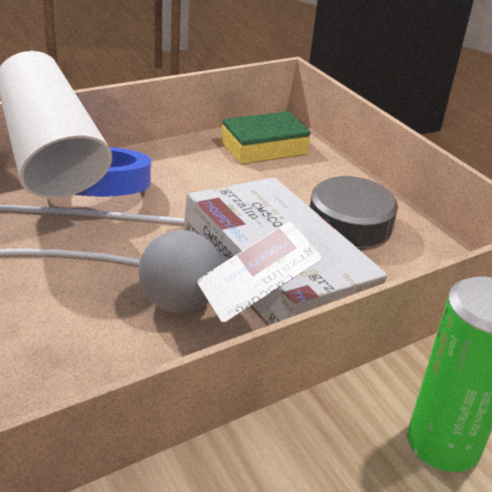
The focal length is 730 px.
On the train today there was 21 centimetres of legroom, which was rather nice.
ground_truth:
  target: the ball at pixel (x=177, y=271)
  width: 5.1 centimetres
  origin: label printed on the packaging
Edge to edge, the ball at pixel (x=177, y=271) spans 5.1 centimetres.
